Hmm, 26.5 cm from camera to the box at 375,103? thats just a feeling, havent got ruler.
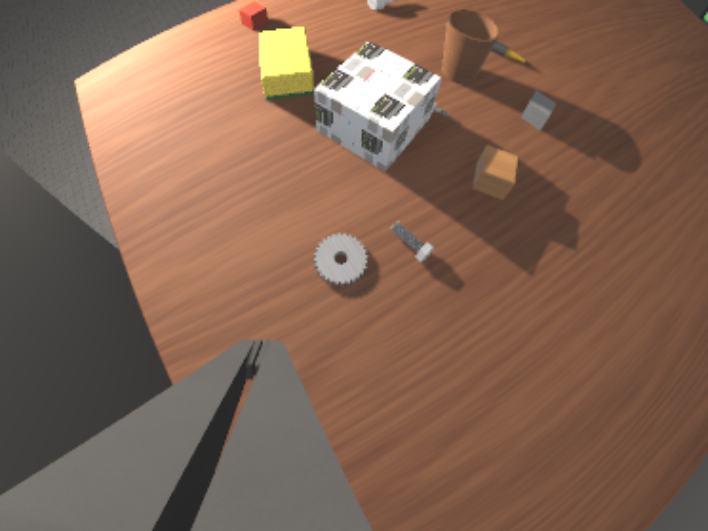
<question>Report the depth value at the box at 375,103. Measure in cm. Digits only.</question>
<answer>37.4</answer>
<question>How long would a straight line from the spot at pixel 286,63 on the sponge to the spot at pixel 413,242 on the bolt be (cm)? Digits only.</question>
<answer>25.8</answer>
